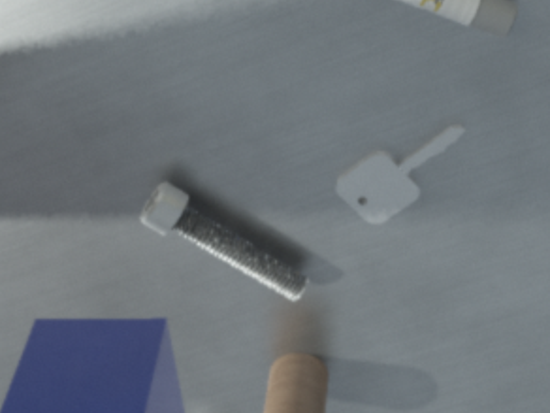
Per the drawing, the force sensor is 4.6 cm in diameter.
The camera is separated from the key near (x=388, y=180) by 37 cm.
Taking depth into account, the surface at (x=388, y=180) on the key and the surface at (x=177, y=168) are 8.3 cm apart.
